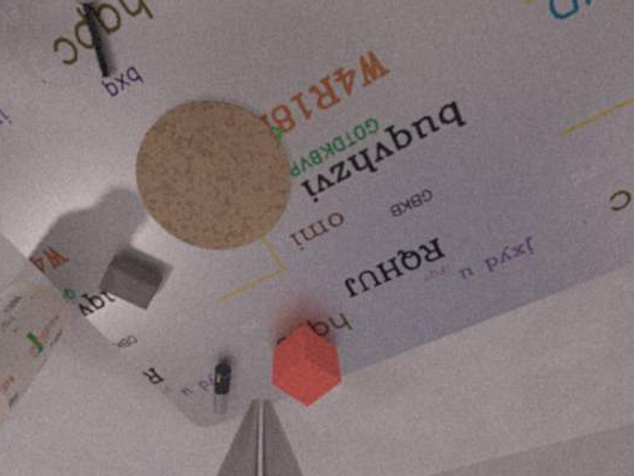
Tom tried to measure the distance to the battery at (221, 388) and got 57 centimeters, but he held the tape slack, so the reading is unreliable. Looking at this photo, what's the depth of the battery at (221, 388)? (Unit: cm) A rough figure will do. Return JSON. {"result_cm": 35}
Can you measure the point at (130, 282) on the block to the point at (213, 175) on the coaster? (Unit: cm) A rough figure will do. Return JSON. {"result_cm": 10}
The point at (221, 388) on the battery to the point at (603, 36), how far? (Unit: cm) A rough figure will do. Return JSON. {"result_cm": 35}
